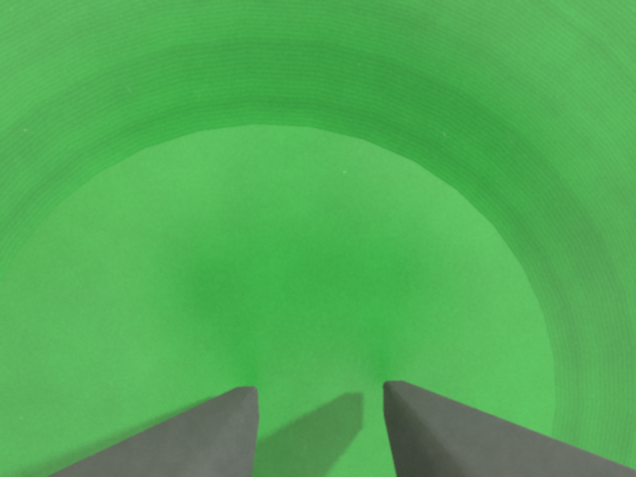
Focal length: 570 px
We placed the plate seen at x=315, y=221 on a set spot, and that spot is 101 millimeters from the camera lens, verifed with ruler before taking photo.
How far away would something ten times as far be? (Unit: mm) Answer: 1010 millimeters.
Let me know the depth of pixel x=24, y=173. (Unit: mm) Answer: 95 millimeters.
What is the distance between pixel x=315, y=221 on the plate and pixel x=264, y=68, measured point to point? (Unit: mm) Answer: 27 millimeters.
